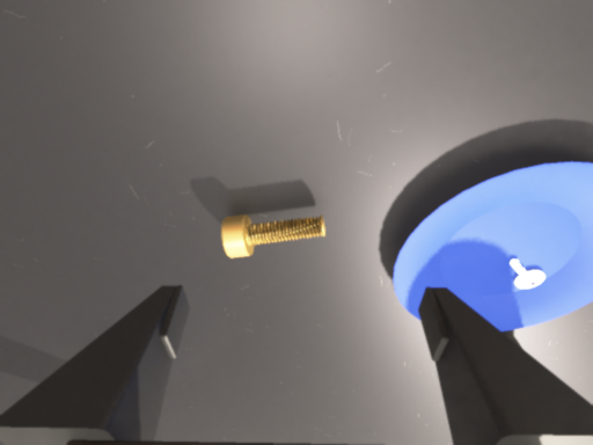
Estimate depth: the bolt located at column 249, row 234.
10.1 inches
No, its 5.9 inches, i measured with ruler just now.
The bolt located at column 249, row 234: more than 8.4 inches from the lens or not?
no
